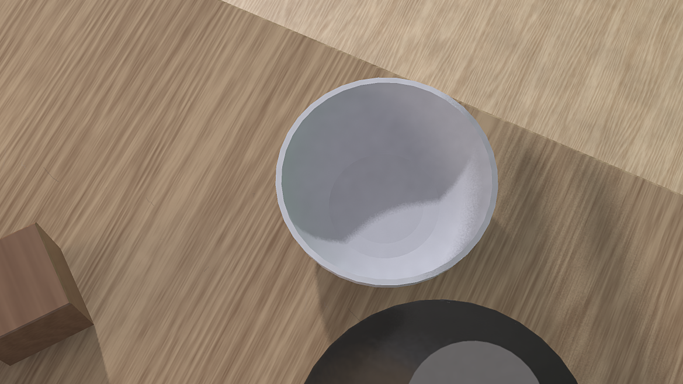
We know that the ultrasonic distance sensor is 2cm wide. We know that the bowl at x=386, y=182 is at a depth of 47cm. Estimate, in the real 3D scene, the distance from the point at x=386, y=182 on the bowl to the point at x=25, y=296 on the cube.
Straight line: 16.8cm.
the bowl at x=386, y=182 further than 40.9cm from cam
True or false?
True.
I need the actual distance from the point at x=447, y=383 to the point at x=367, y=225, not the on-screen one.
28.4cm
